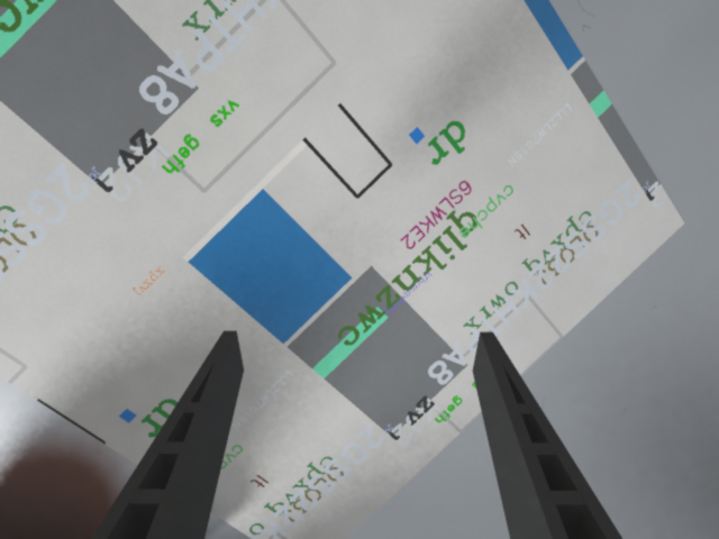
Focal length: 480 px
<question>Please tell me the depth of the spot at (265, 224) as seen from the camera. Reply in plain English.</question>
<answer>Around 15.8 centimetres.</answer>
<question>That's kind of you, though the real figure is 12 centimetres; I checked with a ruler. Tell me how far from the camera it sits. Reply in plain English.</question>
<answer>The stated value is 12 centimetres.</answer>
